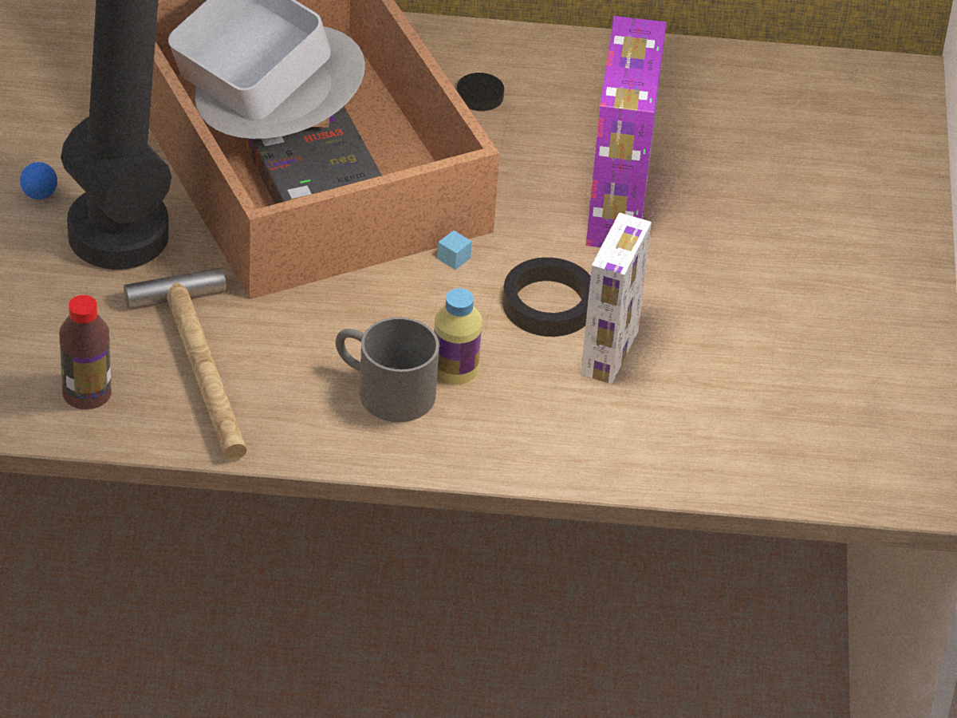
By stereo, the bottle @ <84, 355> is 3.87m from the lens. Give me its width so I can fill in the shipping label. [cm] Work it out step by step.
Distance from the camera ≈ 387.0 cm (from the question)
Opposite edges: (59, 353), (109, 351)
Apparent size = sqrt((109 - 59)^2 + (353 - 351)^2) = 50 px
Focal length ≈ 3260 px
Actual size = distance from the camera * apparent size / focal length = 387.0 * 50 / 3260 = 5.9 cm
